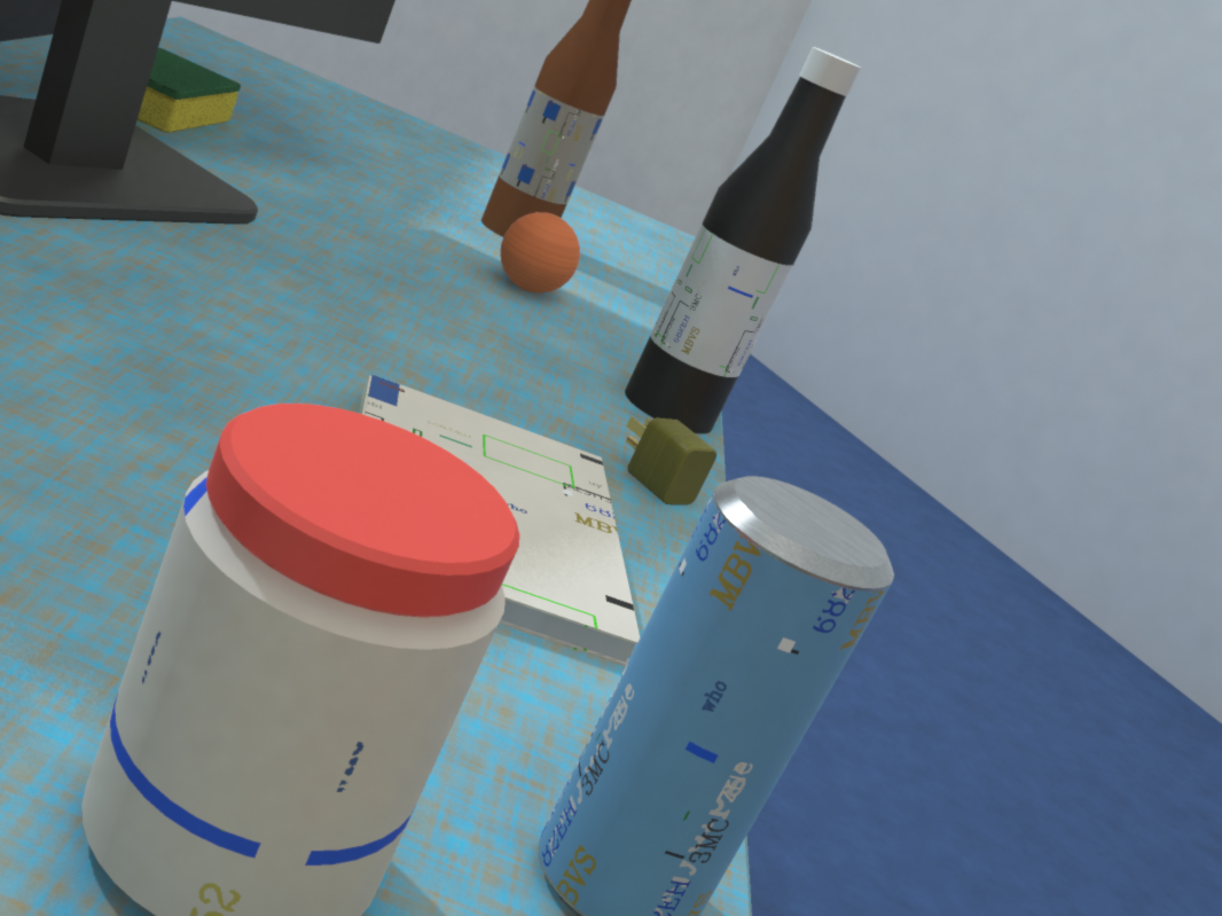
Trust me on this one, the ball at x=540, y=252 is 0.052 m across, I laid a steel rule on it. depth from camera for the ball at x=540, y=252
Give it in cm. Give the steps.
True size ≈ 5.2 cm, as given
Endpoints: (512, 280), (568, 224)
Size in the image = √((568 - 512)² + (280 - 224)²) = 79 px
Focal length ≈ 1400 px
Distance from the camera = focal length · true size / size in the image = 1400 · 5.2 / 79 = 92.2 cm
